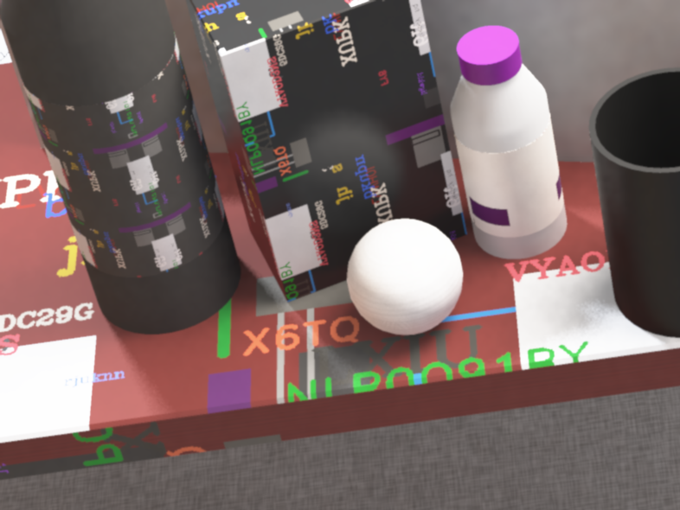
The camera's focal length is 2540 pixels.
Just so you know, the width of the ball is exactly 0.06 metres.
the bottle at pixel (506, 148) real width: 0.05 metres.
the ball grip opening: 0.06 metres.
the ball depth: 1.32 metres.
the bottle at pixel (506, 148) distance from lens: 1.34 metres.
